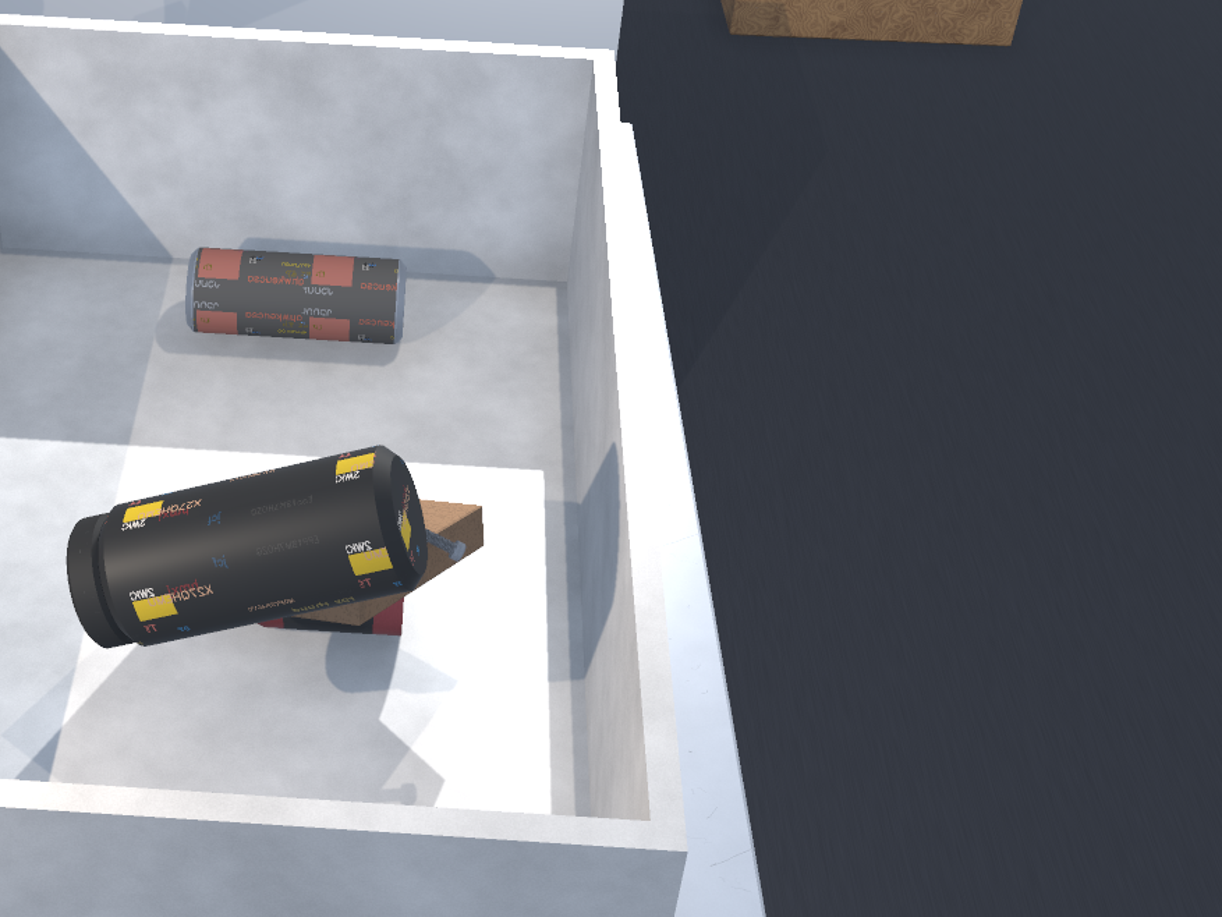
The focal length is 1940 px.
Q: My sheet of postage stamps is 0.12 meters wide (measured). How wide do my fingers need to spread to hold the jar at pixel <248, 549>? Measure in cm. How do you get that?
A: Depth ≈ 84.4 cm
Endpoints: (230, 479), (261, 622)
Size in pixels = √((261 - 230)² + (622 - 479)²) = 146 px
Real size = depth × size in pixels / focal length = 84.4 × 146 / 1940 = 6.4 cm
